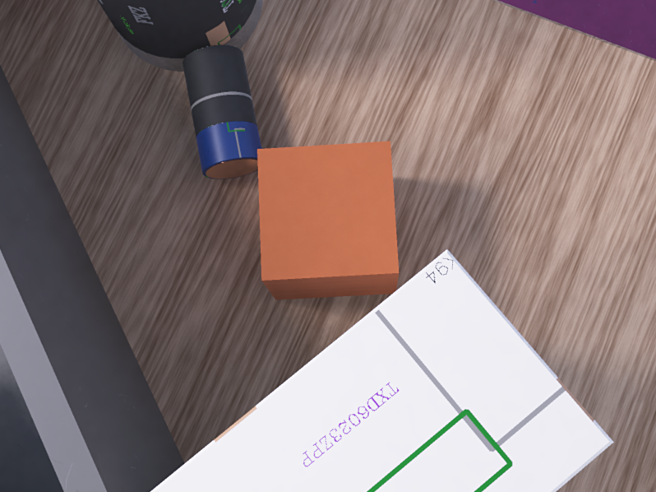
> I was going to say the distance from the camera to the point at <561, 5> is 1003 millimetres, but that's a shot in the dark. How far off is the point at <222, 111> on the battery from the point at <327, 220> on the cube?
about 72 millimetres
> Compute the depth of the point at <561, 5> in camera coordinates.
about 1237 millimetres
